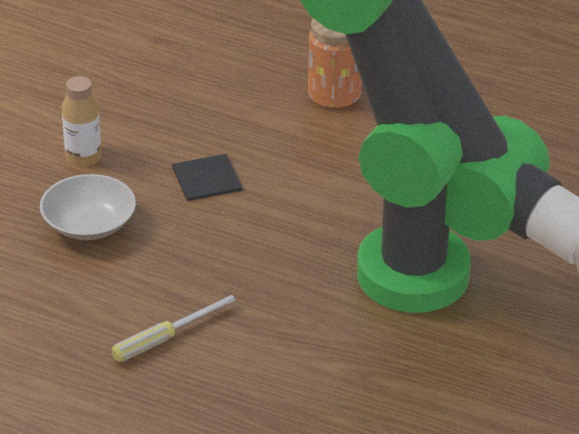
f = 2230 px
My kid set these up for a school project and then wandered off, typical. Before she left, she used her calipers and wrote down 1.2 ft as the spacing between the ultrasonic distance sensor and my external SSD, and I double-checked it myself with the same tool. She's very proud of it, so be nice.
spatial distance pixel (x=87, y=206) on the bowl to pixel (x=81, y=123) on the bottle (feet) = 0.3
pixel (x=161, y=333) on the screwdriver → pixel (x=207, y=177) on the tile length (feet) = 1
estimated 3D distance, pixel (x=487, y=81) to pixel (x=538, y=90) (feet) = 0.2
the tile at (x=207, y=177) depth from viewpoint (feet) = 8.8
